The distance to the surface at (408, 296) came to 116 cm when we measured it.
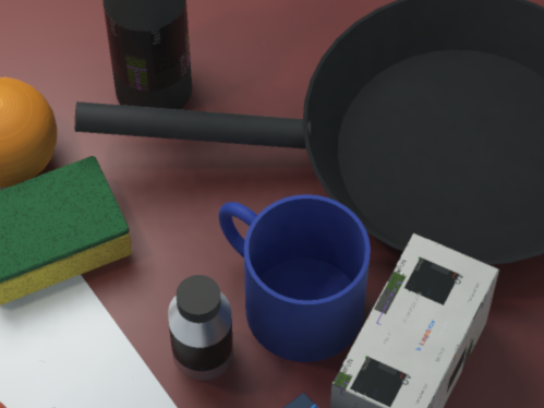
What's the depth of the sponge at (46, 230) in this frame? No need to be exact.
That's 124 cm.
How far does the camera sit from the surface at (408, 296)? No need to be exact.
The depth is 116 cm.
